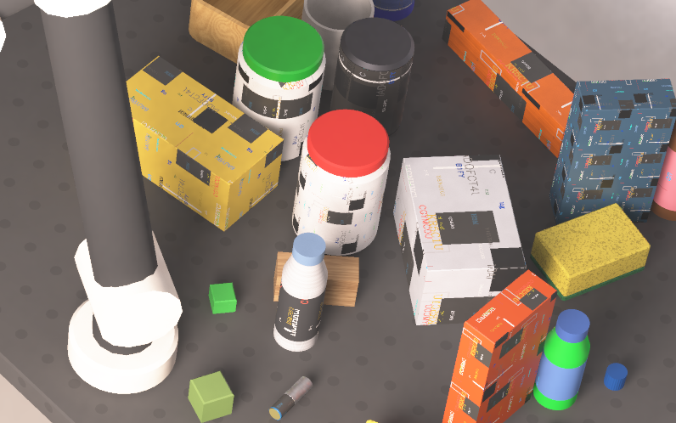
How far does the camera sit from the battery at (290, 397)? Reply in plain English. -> 9.4 ft.
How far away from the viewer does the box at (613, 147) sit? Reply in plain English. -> I'd say 9.8 ft.
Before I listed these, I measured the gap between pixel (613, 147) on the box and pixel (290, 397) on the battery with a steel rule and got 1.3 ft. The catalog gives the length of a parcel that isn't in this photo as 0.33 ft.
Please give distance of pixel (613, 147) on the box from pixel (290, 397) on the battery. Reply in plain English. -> Straight line: 1.3 ft.
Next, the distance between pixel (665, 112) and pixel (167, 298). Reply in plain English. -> 1.7 ft
